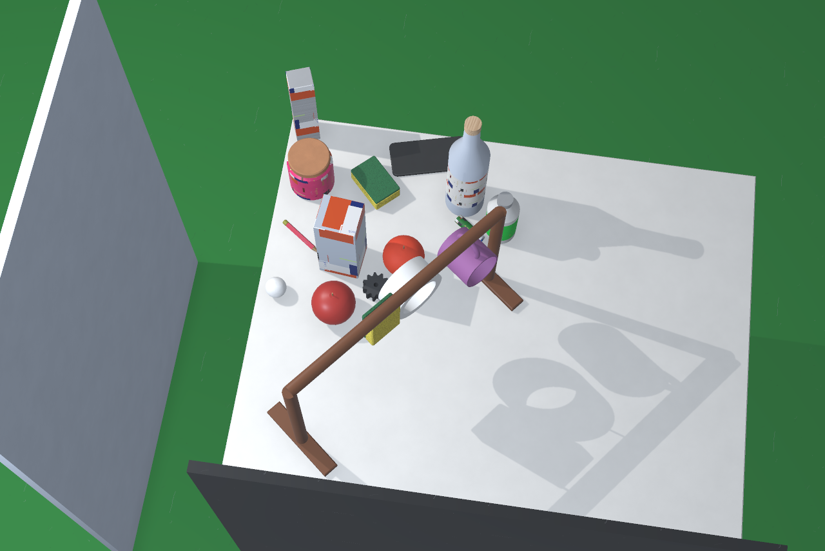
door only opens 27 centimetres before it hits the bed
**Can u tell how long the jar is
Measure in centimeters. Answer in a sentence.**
The span of the jar along its longest direction is 12 centimetres.

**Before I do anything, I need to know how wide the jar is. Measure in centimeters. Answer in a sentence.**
The true width of the jar is 8 centimetres.

